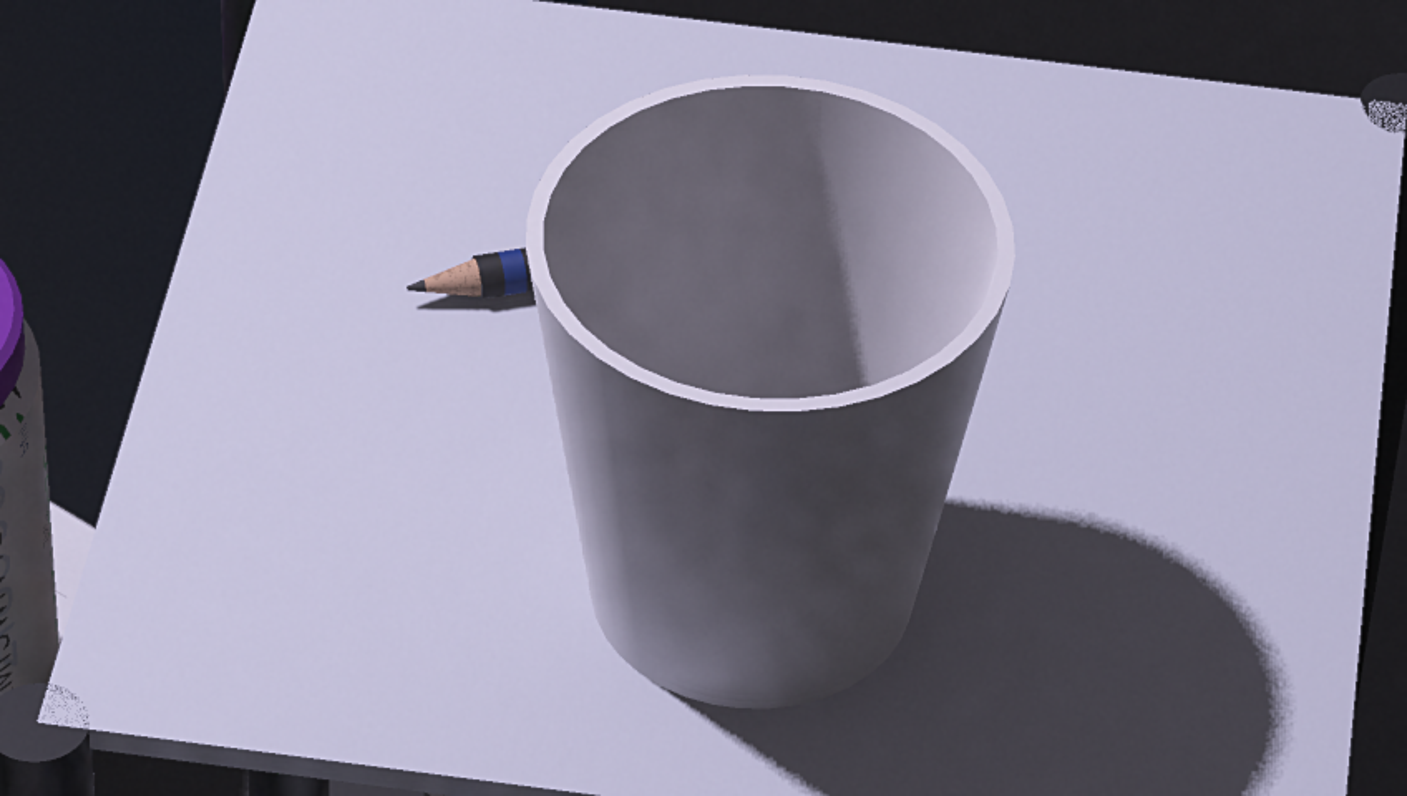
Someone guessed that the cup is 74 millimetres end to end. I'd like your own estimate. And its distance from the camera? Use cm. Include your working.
Real size ≈ 11.3 cm
Endpoints: (641, 673), (819, 80)
Apparent size = √((819 − 641)² + (673 − 80)²) = 619 px
Focal length ≈ 5860 px
Distance from the camera = focal length × real size ÷ apparent size = 5860 × 11.3 ÷ 619 = 107.0 cm
